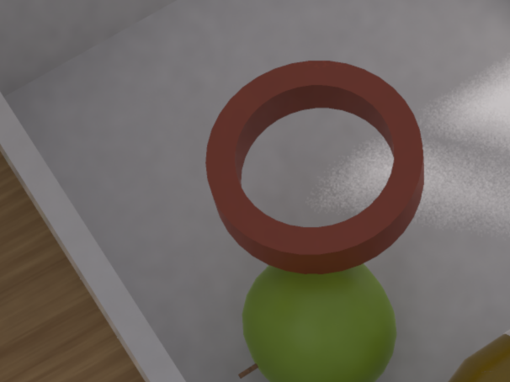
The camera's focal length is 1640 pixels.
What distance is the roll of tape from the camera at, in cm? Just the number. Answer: 80.9
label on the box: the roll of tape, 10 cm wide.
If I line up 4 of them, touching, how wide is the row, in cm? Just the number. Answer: 40
